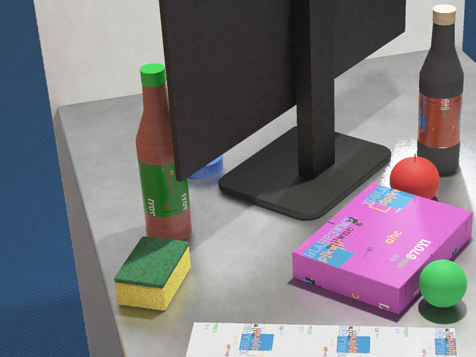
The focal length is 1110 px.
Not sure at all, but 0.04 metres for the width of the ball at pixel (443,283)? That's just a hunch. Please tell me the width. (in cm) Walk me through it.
Depth ≈ 126.6 cm
Edges: (426, 266), (460, 300)
Size in the image = √((460 − 426)² + (300 − 266)²) = 48 px
Actual size = depth × size in the image / focal length = 126.6 × 48 / 1110 = 5.5 cm
